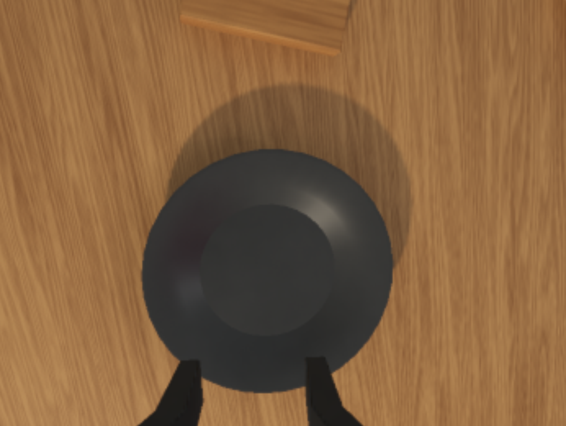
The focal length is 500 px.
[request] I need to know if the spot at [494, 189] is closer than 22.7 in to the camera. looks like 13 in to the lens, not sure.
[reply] yes
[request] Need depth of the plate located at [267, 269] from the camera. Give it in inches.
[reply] It's roughly 13.6 in from the lens.
